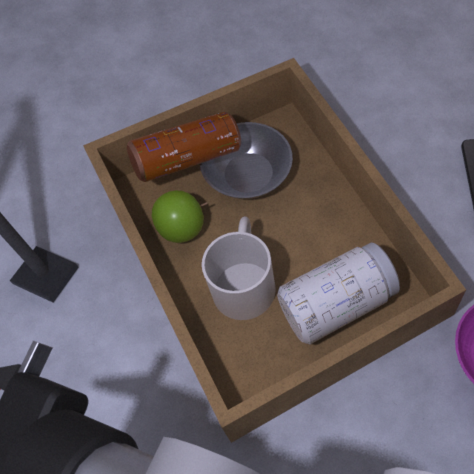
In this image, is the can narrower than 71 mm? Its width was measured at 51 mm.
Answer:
yes
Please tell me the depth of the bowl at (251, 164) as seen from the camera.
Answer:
869 mm
